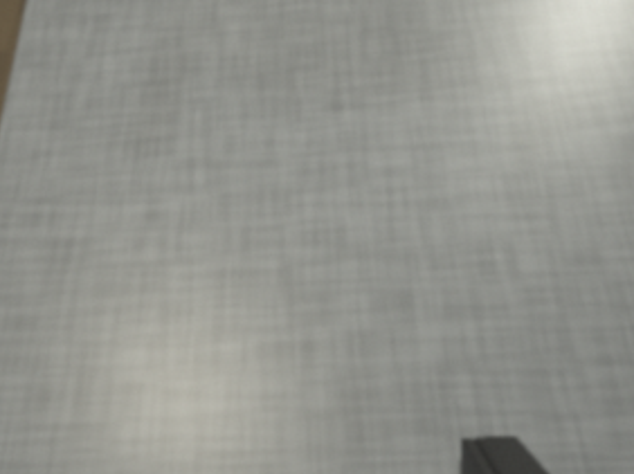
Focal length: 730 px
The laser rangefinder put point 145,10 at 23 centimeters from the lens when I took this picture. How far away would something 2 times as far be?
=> 46 centimeters.
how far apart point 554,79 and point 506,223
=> 5 centimeters.
